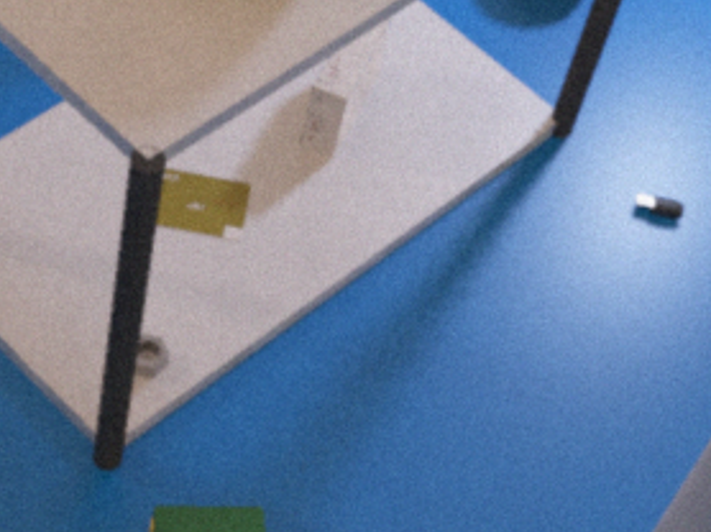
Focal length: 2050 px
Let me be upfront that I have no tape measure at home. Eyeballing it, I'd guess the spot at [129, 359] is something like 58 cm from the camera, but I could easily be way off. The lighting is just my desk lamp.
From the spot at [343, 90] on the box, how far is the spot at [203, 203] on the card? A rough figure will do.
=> Approx. 13 cm
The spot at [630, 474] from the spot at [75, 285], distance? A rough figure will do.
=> Approx. 41 cm
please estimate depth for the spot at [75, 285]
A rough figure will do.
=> Approx. 143 cm
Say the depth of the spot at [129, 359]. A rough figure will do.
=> Approx. 126 cm
